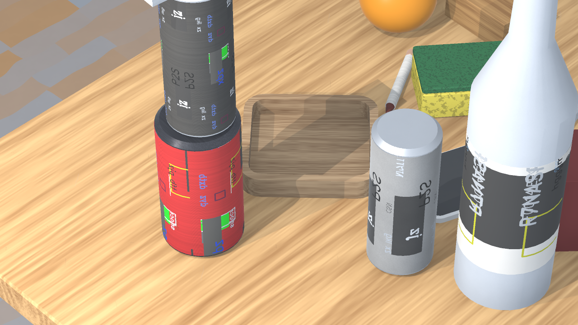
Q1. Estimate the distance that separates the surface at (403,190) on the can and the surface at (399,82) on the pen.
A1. 0.24 meters

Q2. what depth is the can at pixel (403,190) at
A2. 1.23 meters

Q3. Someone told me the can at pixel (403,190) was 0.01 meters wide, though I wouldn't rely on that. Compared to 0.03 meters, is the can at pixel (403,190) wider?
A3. yes

